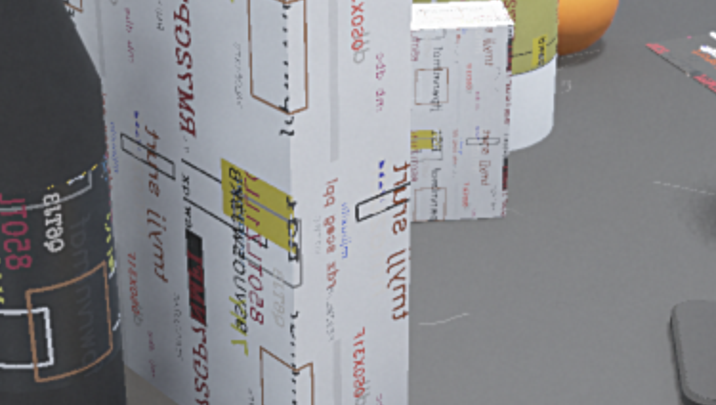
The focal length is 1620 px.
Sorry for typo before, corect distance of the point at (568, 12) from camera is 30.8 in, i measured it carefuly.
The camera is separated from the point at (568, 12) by 30.8 in.
